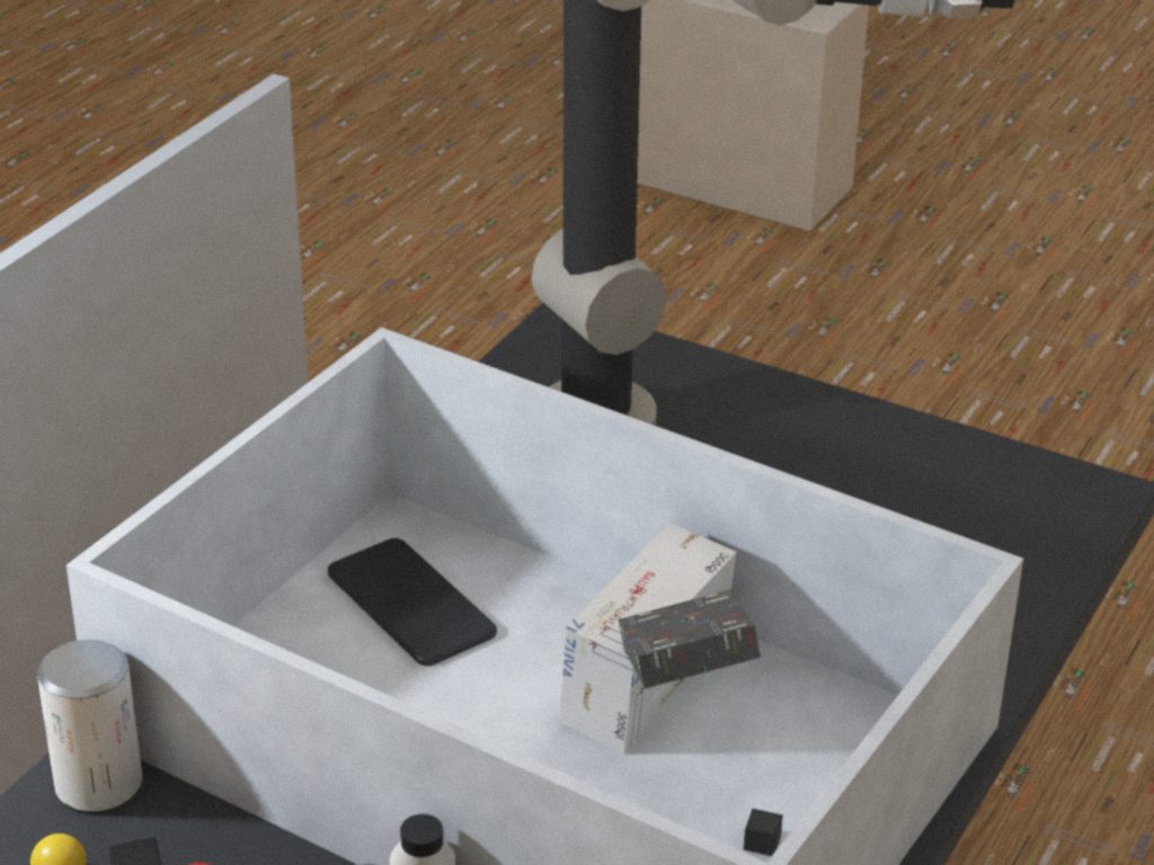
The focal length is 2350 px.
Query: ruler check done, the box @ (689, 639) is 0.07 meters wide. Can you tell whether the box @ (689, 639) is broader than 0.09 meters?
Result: no
